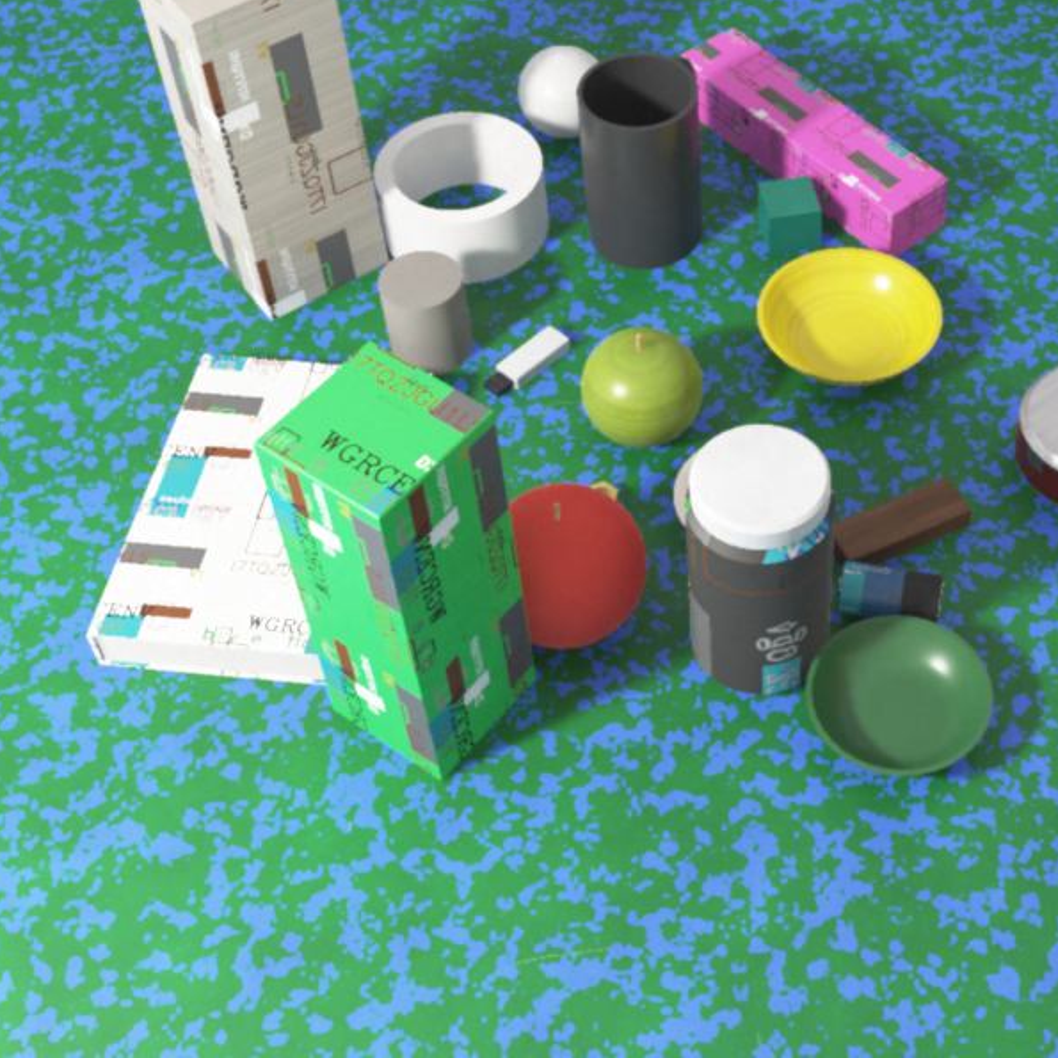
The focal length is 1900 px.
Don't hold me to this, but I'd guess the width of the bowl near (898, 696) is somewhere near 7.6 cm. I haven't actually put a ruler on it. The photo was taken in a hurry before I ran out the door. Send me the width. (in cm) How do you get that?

Depth ≈ 90.8 cm
Edge pixels: (806, 696), (991, 696)
Apparent span = 991 - 806 = 185 px
True span = depth * apparent span / focal length = 90.8 * 185 / 1900 = 8.8 cm
